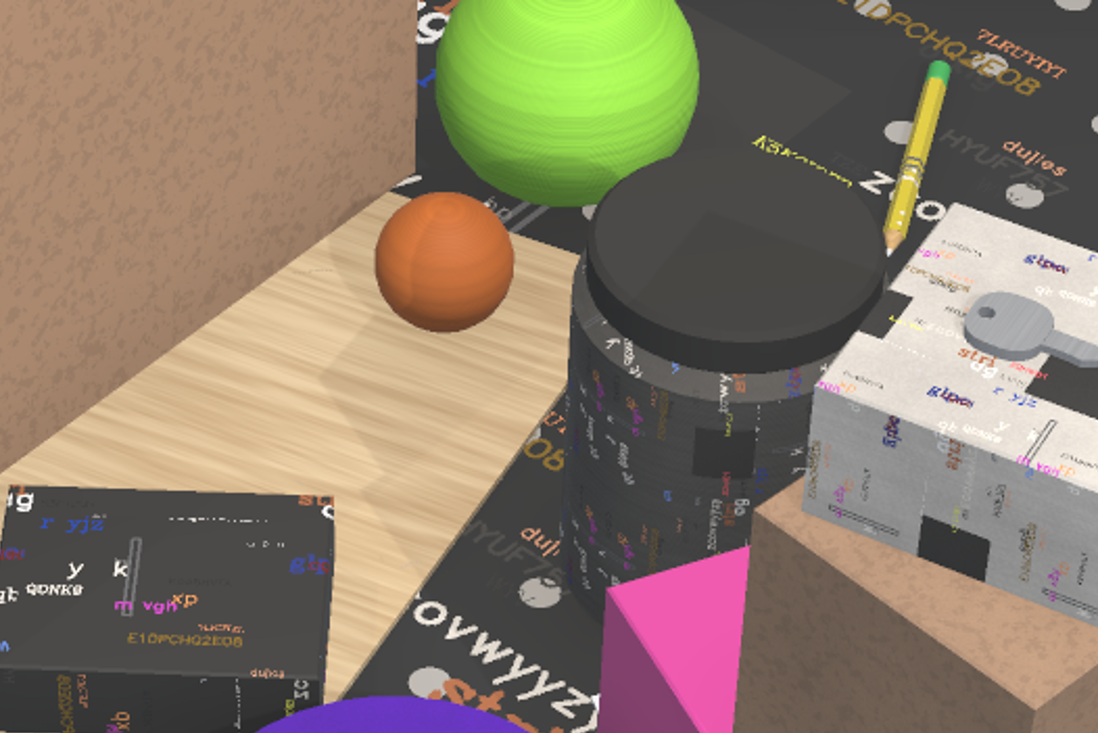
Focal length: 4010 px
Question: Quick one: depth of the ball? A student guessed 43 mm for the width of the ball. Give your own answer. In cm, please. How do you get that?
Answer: Actual size ≈ 4.2 cm
Edges: (374, 262), (512, 262)
Apparent size = 512 - 374 = 138 px
Depth = focal length · actual size / apparent size = 4010 · 4.2 / 138 = 122.0 cm
